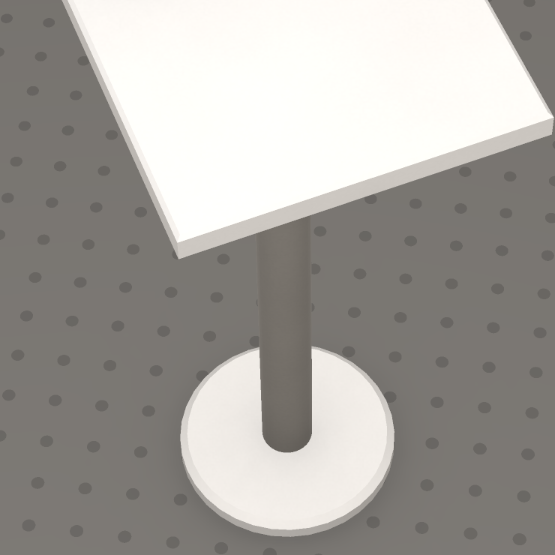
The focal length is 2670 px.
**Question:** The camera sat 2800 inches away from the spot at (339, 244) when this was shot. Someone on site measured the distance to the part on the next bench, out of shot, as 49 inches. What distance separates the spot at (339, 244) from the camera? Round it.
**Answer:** It looks closer to 30 inches, so I'd double-check that 2800 inches.

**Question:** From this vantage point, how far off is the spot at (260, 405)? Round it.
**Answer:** Estimated at 29 inches.

